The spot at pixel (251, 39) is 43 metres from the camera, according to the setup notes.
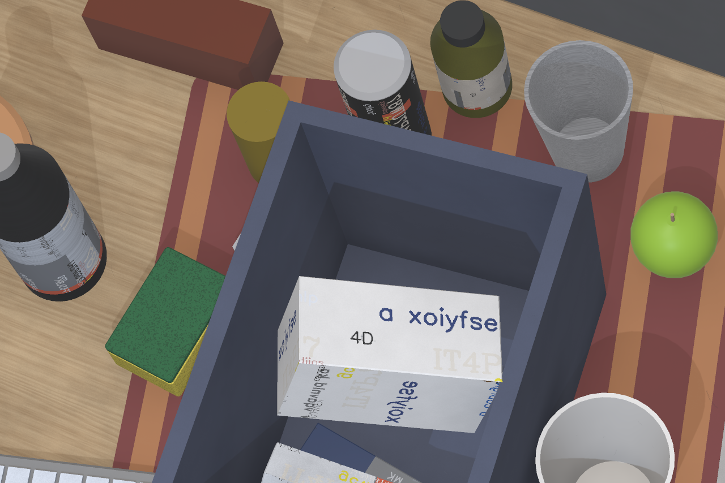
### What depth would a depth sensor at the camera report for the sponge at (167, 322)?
1.98 metres

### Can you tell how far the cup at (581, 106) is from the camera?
2.01 metres

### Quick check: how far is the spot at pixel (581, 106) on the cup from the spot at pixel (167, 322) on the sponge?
0.33 metres

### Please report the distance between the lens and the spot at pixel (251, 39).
Roughly 2.02 metres. The 43 metres figure must have the wrong number or unit.

